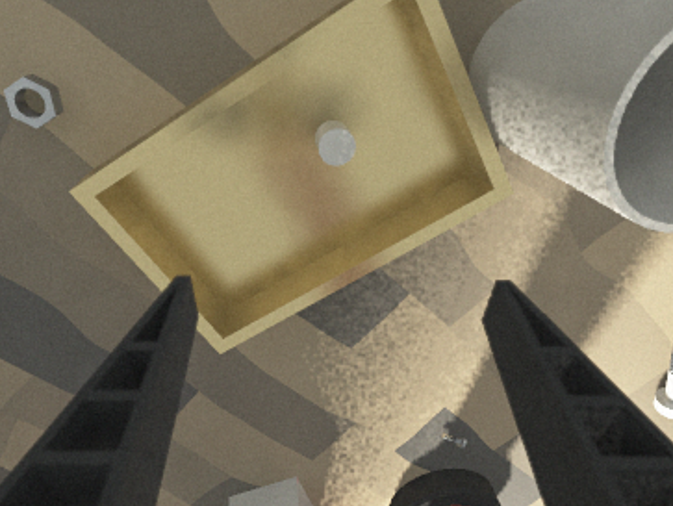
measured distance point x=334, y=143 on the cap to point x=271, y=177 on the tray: 4.1 cm
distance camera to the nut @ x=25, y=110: 20.6 cm
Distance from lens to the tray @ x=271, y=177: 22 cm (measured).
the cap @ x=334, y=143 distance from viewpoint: 20 cm
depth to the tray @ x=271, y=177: 22 cm
